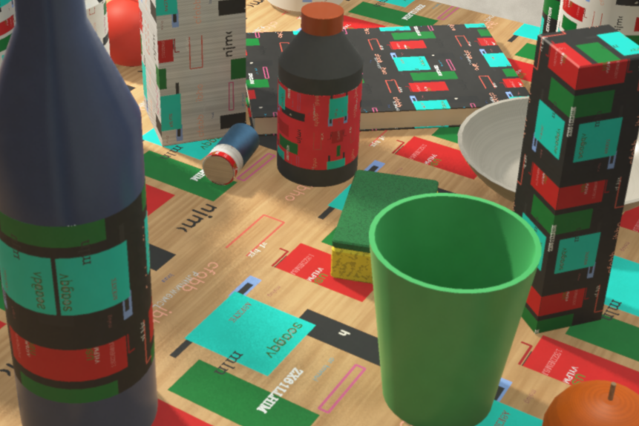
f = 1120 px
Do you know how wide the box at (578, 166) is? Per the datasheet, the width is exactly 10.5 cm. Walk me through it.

True size = 10.5 cm (as stated)
There's nothing to calculate: the width is 10.5 cm.
